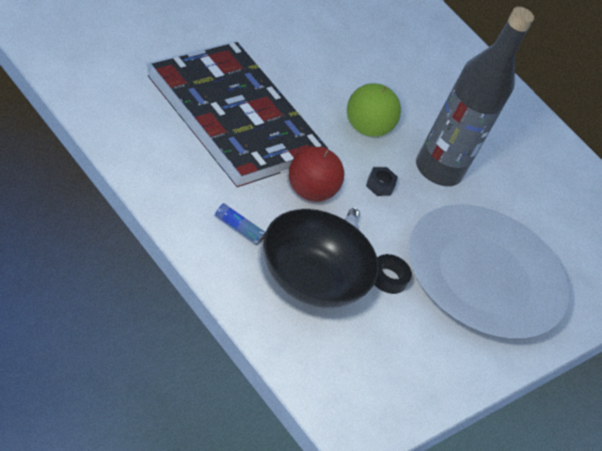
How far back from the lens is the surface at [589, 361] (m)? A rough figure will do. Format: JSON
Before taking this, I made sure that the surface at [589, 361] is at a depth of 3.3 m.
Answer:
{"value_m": 3.3}
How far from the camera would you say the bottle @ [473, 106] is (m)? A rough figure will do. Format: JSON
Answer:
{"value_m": 2}
